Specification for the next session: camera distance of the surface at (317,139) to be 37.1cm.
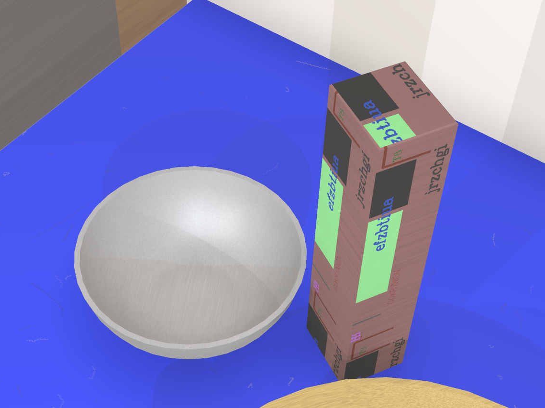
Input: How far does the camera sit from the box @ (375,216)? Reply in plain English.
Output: Approximately 44.9cm.
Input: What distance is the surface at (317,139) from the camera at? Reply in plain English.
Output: Around 68.7cm.
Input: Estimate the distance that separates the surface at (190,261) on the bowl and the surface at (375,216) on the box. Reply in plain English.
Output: ~18.9cm
